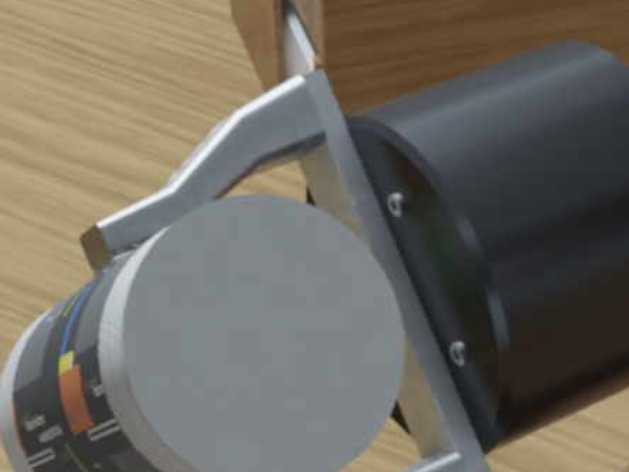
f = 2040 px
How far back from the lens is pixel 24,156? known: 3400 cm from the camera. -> I think there's been a mix-up: it looks like 174.7 cm, not 3400 cm.
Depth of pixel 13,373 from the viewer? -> 42.8 cm
